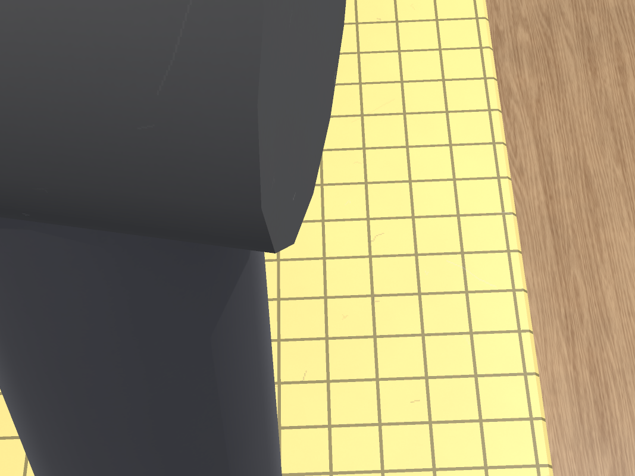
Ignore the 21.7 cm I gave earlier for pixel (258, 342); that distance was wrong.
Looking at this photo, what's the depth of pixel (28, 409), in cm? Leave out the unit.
25.3
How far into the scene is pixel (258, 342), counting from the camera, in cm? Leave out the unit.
26.2
